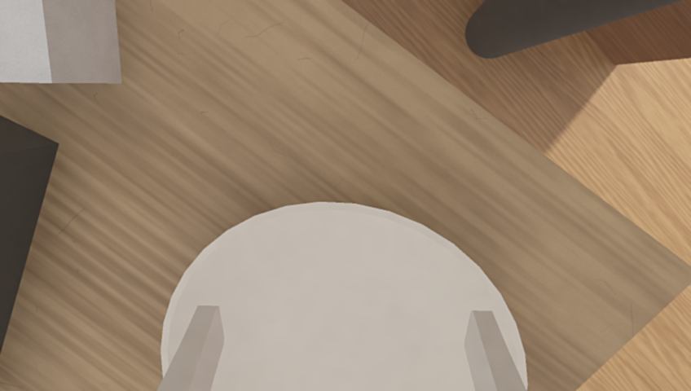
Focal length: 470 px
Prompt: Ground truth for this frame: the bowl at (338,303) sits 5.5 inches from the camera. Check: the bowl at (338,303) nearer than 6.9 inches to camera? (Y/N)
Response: Y

